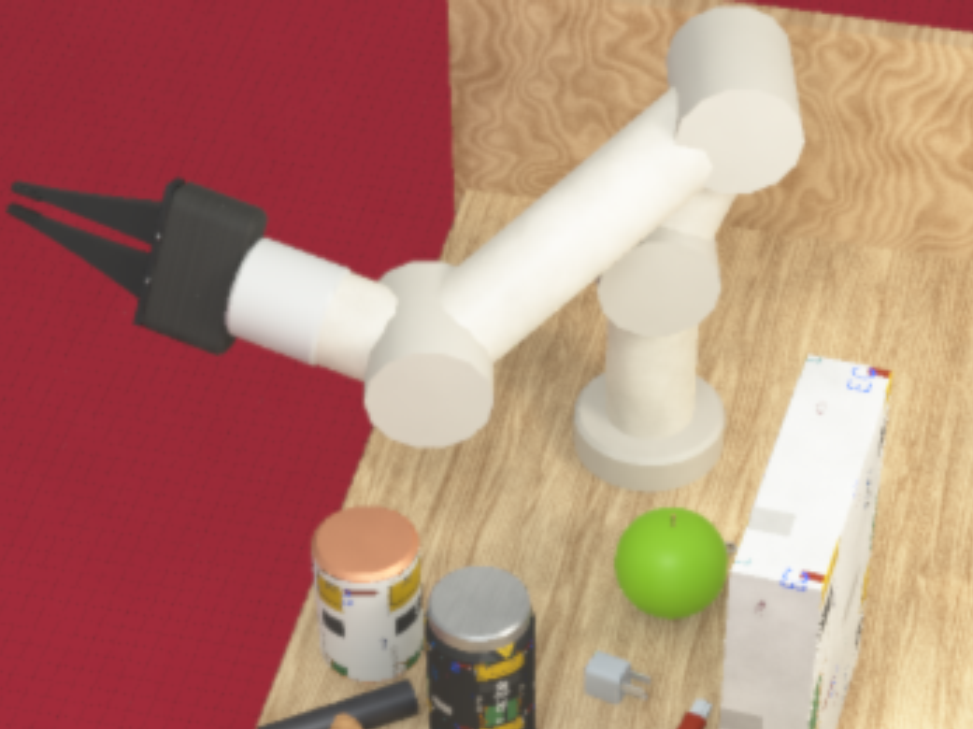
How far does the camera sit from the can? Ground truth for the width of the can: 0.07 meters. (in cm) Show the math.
Actual size = 7.0 cm (from the question)
Edge pixels: (317, 595), (418, 590)
Apparent size = sqrt((418 - 317)**2 + (595 - 590)**2) = 101 px
Focal length ~ 2770 px
Depth = focal length * actual size / apparent size = 2770 * 7.0 / 101 = 192.0 cm
